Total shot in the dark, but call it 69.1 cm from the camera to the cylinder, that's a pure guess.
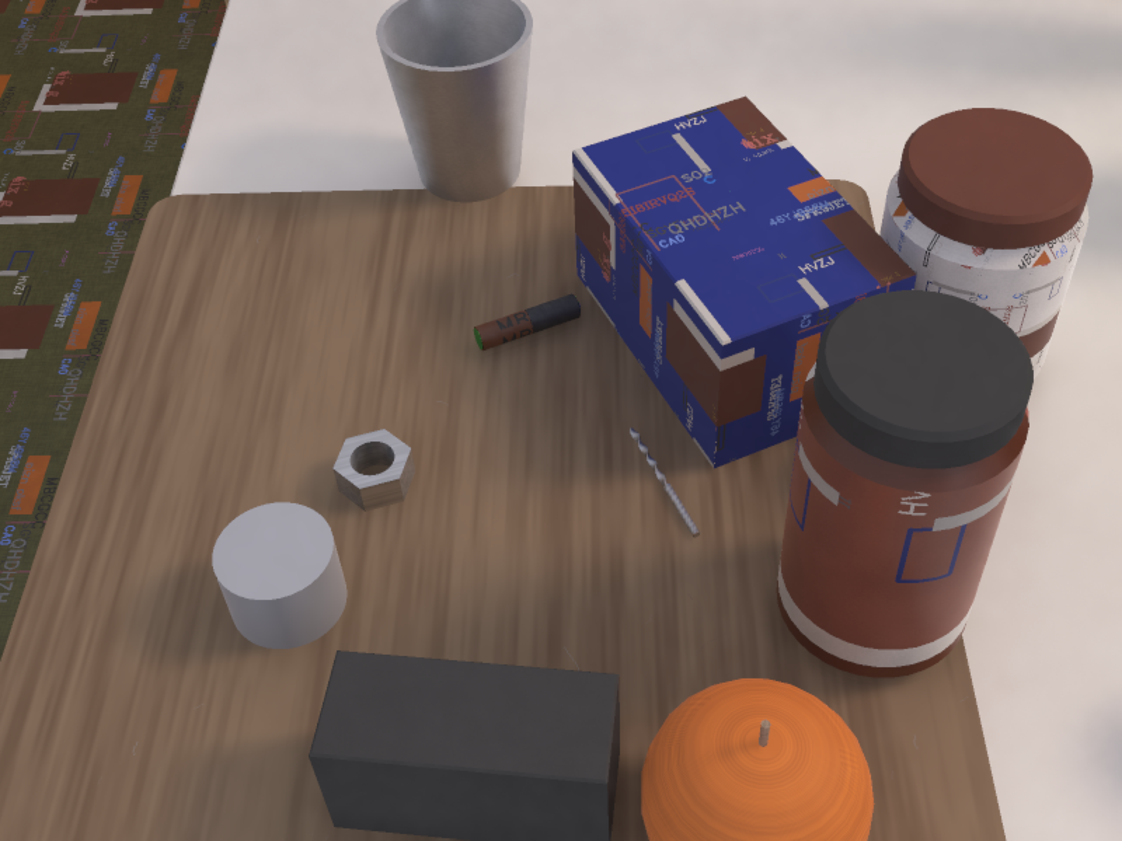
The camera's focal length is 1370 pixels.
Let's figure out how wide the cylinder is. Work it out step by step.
Distance: about 45.4 cm
Edge pixels: (223, 594), (336, 557)
Span in the image = sqrt((336 - 223)^2 + (594 - 557)^2) = 119 px
Real span = distance * span in the image / focal length = 45.4 * 119 / 1370 = 3.9 cm
